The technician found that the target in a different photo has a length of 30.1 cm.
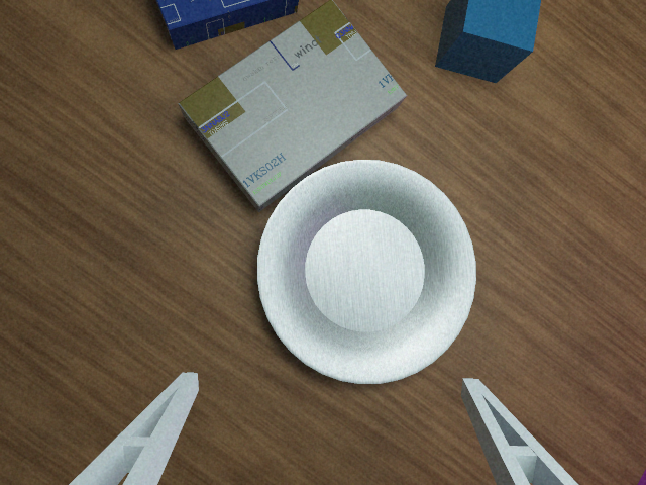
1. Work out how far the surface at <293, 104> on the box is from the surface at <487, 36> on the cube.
approximately 15.8 cm
